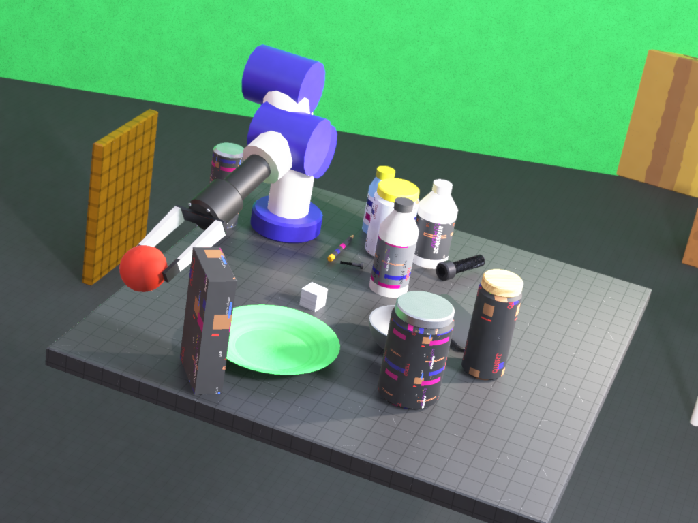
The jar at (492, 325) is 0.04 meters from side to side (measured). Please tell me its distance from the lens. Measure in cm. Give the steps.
Real span ≈ 4.0 cm (as stated)
Opposite edges: (471, 320), (513, 329)
Apparent span = √((513 - 471)² + (329 - 320)²) = 43 px
Focal length ≈ 1450 px
Depth = focal length × real span / apparent span = 1450 × 4.0 / 43 = 134.9 cm
